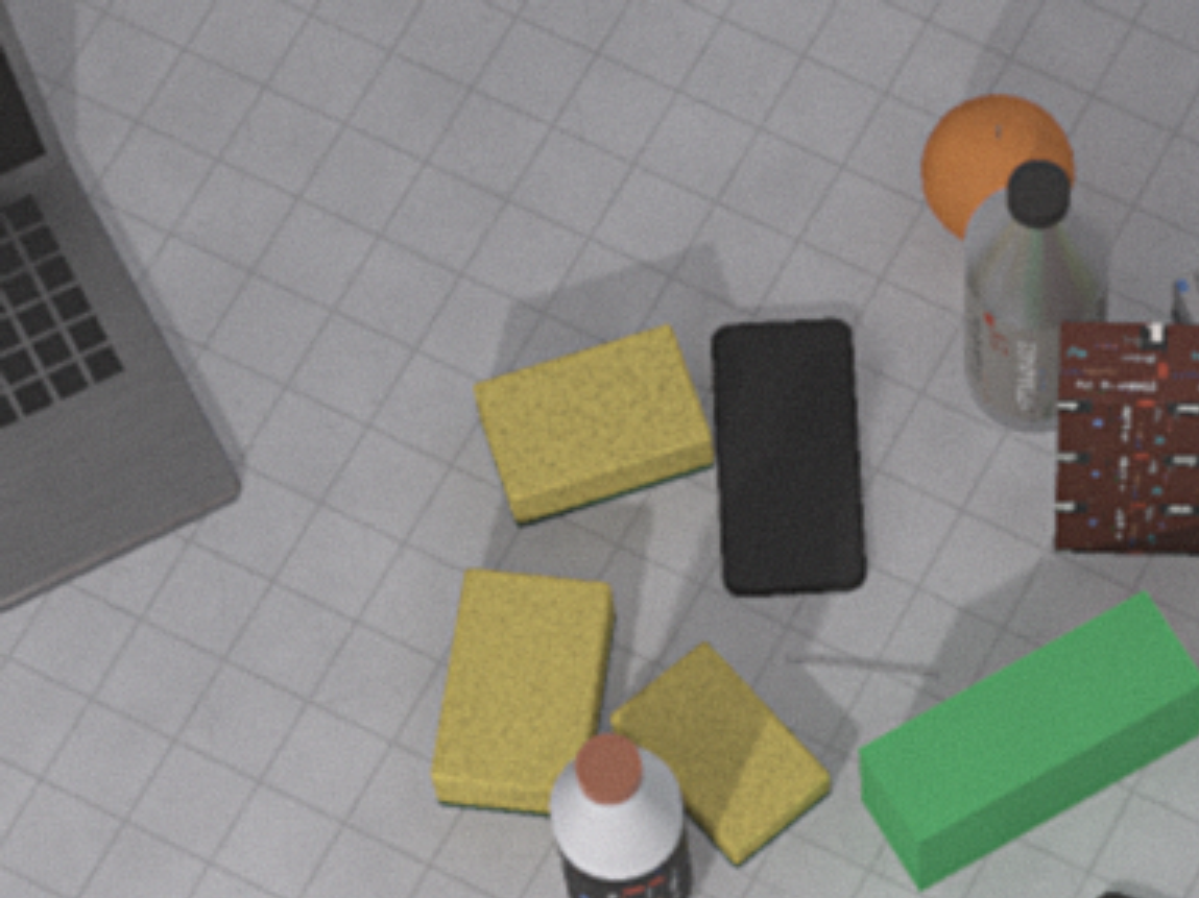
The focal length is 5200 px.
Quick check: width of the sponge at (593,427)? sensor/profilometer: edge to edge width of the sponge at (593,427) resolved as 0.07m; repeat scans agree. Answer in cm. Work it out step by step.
True size = 7.0 cm (as stated)
There's nothing to calculate: the width is 7.0 cm.
